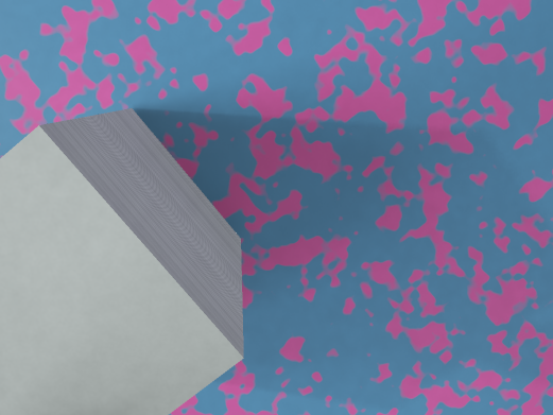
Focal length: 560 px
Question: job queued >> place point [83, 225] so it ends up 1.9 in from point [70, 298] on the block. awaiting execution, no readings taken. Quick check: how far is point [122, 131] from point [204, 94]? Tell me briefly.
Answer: Roughly 1.6 in in a straight line.

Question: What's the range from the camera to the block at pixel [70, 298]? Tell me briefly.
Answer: Depth: 4 in.

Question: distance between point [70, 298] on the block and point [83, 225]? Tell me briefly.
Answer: 0.6 in or so.

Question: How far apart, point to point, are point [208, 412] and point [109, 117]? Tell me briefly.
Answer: 4.6 in

